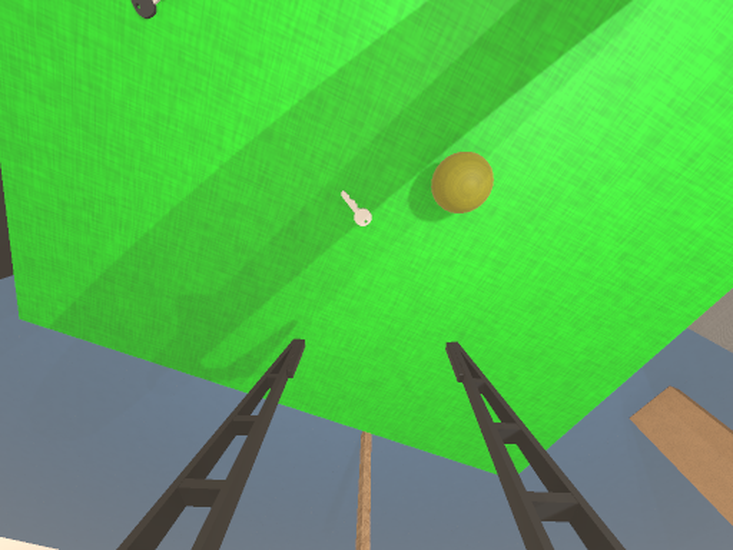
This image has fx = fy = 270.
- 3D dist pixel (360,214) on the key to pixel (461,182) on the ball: 12.2 cm
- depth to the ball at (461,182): 25.4 cm
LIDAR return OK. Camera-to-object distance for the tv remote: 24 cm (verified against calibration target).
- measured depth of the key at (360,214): 32.5 cm
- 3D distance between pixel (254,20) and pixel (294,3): 4.2 cm
